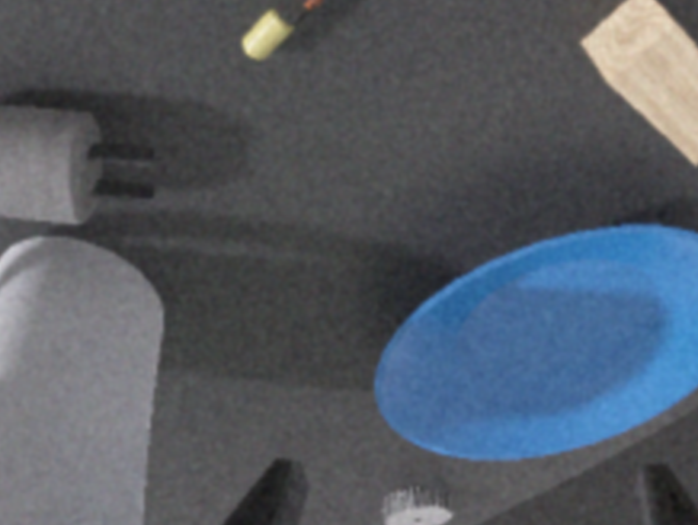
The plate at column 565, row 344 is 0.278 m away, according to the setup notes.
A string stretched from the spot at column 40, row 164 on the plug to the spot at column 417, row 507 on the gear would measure 0.318 m.
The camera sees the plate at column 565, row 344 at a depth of 0.278 m.
